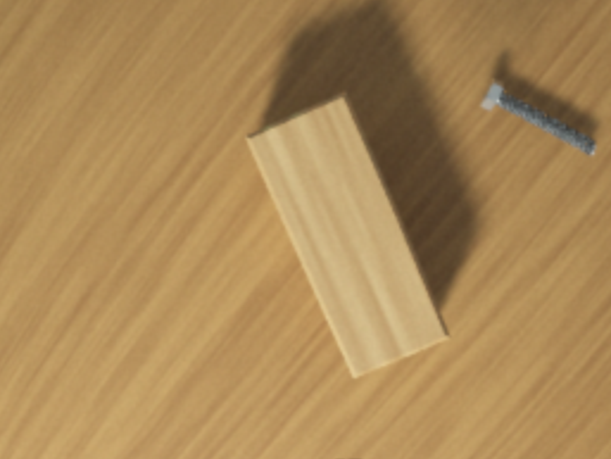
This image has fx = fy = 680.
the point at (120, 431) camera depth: 24.7 centimeters
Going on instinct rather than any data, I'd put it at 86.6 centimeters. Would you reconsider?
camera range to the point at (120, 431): 24.7 centimeters
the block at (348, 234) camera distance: 20.6 centimeters
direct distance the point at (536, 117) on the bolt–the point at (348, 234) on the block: 7.7 centimeters
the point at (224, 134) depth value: 23.2 centimeters
